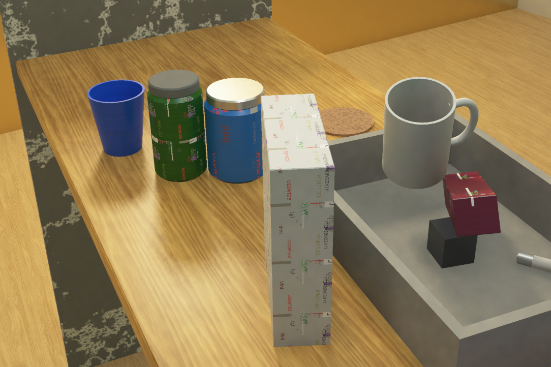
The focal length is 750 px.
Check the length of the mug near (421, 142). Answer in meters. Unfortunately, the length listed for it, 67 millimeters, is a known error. 0.134m
